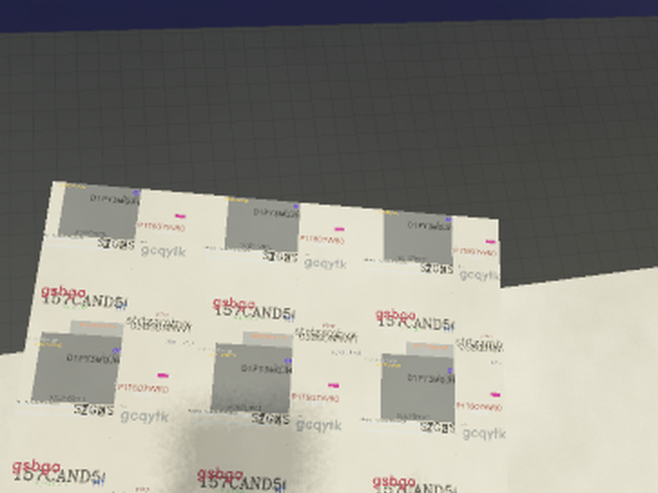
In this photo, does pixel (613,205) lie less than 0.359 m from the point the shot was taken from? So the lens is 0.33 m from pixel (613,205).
yes
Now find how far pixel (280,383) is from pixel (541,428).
~0.1 m
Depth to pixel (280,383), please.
~0.286 m
